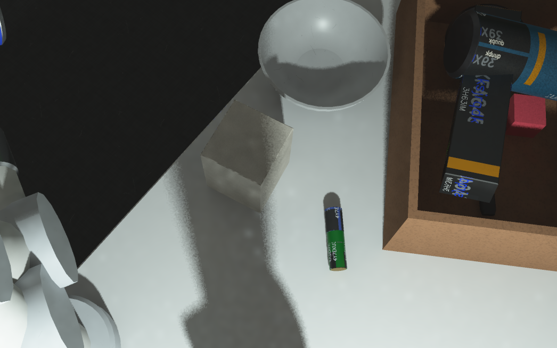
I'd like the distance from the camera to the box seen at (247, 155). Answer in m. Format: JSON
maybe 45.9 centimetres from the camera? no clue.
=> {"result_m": 0.597}
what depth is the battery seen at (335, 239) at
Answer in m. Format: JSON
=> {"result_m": 0.647}
